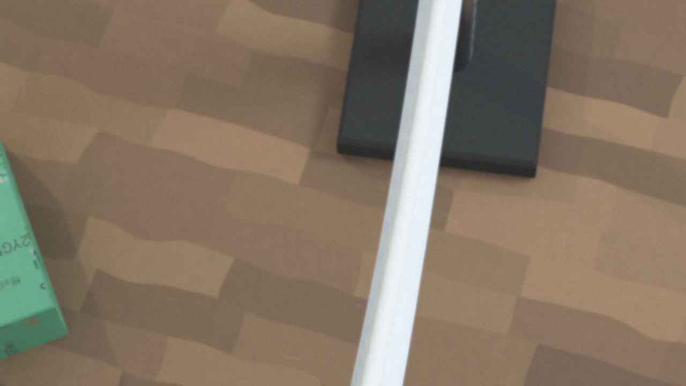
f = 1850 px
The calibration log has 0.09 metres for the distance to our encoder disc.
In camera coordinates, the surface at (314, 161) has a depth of 0.78 metres.
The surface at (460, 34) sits 0.75 metres from the camera.
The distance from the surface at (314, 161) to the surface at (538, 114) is 0.1 metres.
